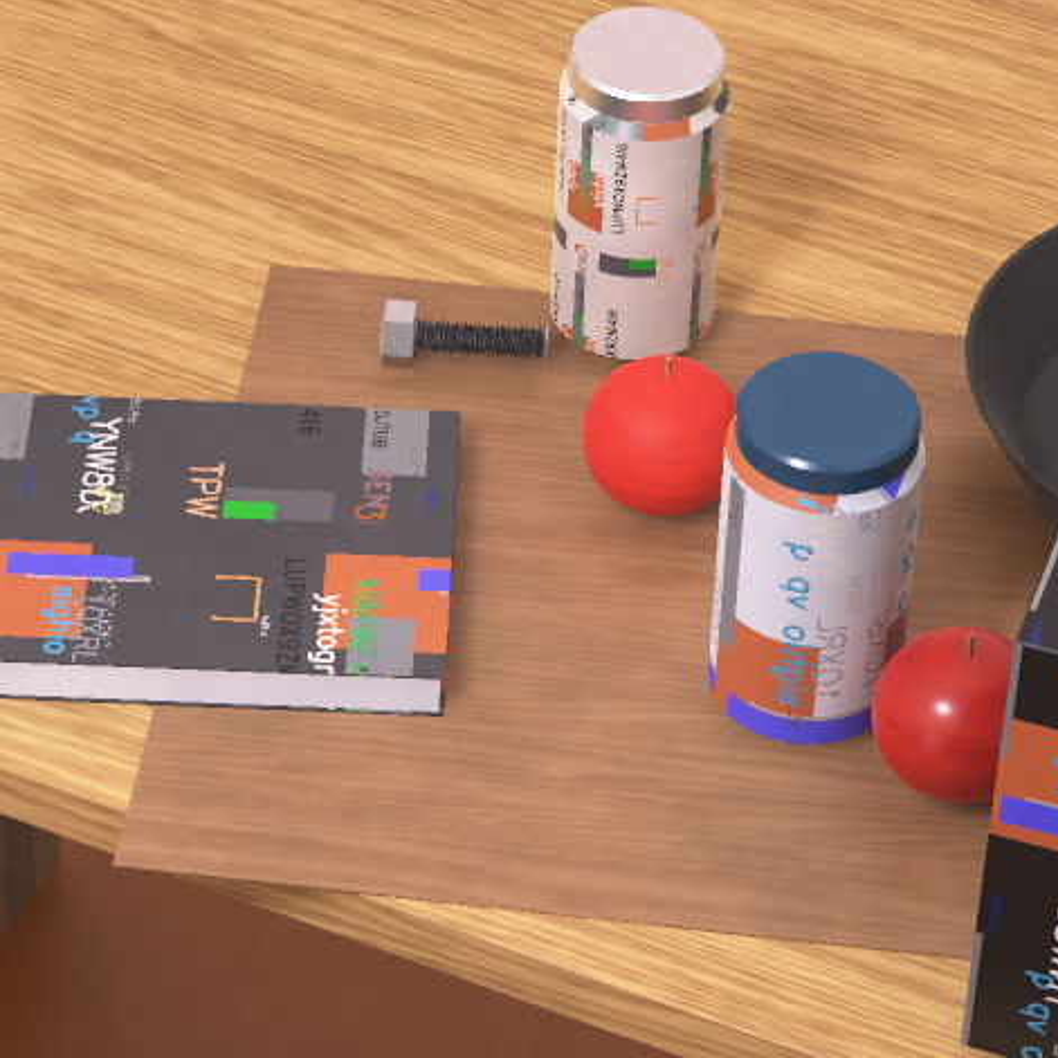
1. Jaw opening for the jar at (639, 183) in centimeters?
7 centimetres
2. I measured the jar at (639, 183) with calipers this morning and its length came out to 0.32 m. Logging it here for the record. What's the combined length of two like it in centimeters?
64 centimetres
